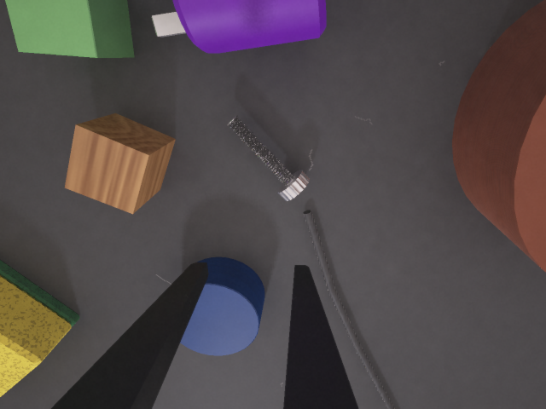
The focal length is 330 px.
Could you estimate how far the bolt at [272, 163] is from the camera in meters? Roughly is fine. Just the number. 0.14
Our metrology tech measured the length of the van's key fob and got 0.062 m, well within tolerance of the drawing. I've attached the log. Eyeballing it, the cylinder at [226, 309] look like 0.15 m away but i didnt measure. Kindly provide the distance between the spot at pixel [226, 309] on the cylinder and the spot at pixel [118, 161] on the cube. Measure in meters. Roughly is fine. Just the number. 0.08
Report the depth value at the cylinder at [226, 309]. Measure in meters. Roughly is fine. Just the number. 0.16
